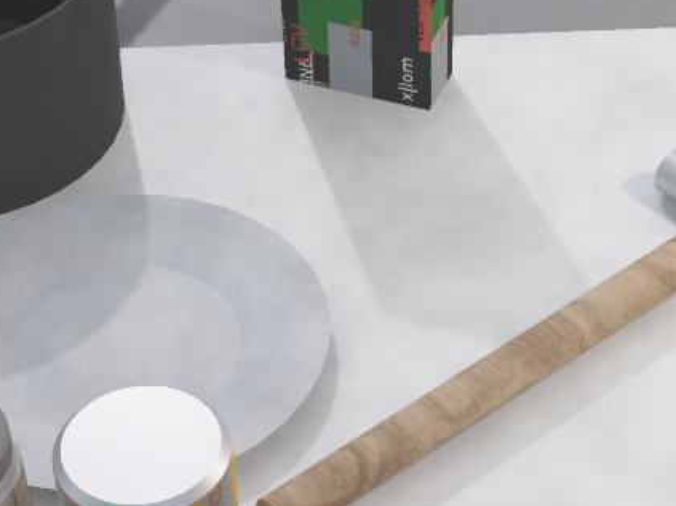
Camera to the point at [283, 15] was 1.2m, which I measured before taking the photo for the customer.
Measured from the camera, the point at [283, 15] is 1.2m away.
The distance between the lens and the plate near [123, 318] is 1.064m.
